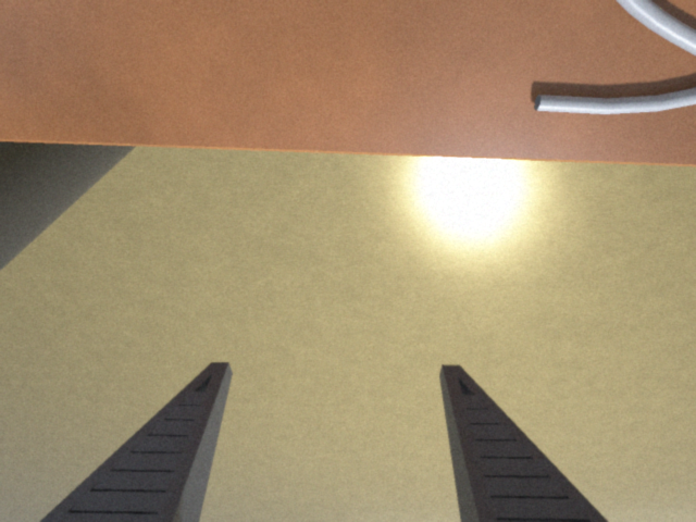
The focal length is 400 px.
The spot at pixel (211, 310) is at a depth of 1244 mm.
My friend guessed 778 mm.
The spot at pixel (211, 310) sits 1244 mm from the camera.
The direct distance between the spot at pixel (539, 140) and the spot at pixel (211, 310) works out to 1205 mm.
